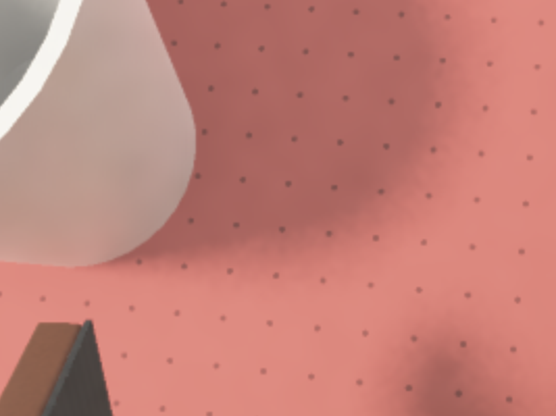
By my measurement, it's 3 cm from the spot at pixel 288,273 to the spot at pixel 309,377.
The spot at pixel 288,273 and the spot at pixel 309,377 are 3 cm apart.
